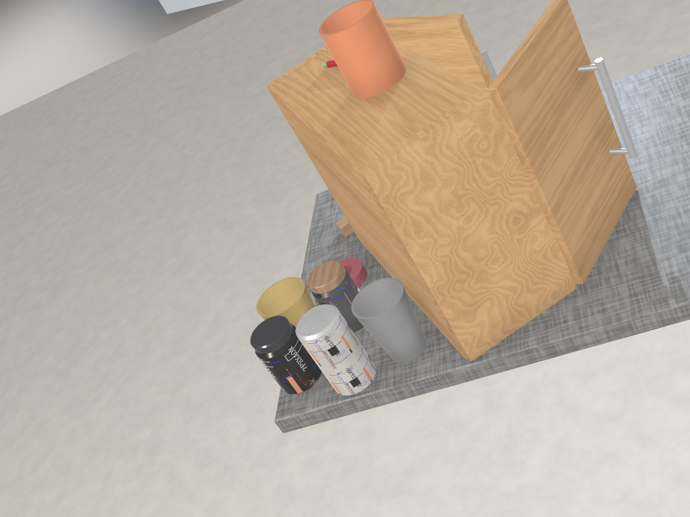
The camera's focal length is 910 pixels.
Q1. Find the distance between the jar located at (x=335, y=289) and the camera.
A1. I'd estimate 51.8 inches.

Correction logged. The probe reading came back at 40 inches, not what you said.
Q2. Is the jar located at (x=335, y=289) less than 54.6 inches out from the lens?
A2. yes

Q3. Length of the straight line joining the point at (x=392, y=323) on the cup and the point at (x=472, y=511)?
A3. Straight line: 30.6 inches.

